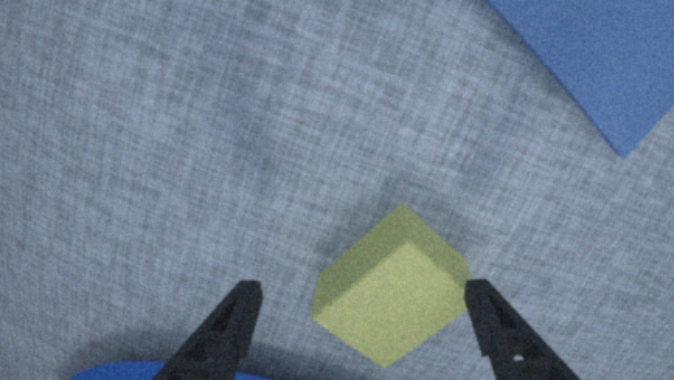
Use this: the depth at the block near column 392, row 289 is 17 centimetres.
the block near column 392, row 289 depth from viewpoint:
17 centimetres
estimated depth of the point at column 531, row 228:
19 centimetres
